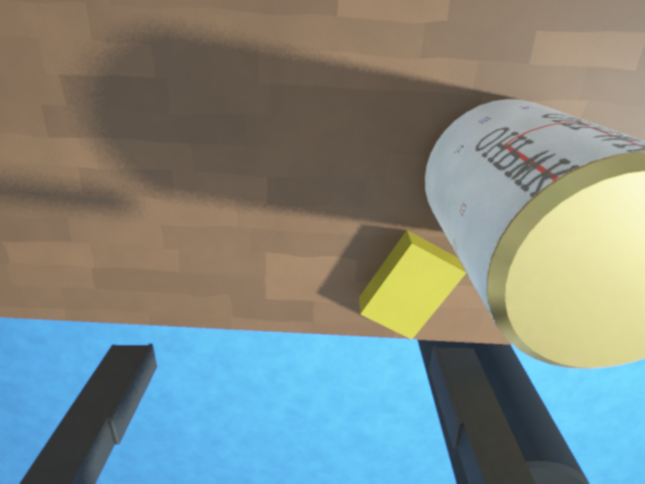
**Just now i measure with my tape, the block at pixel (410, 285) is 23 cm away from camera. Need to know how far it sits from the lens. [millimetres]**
230 mm

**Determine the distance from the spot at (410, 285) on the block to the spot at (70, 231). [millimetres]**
Around 187 mm

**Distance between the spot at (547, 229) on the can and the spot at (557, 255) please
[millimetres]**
Around 9 mm

